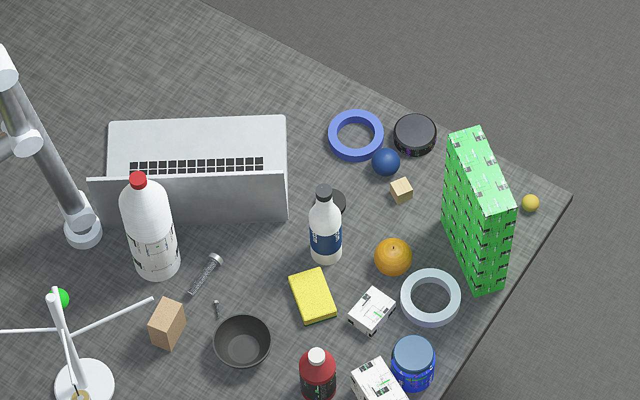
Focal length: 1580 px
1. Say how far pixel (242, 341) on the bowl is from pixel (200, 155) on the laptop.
0.41 meters
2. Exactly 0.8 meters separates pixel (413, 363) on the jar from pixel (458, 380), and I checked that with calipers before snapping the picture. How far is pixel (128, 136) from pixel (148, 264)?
0.33 meters
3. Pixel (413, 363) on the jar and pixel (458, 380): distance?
0.8 meters
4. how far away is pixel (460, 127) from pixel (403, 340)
1.19 meters
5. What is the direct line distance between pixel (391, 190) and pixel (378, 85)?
0.95 meters
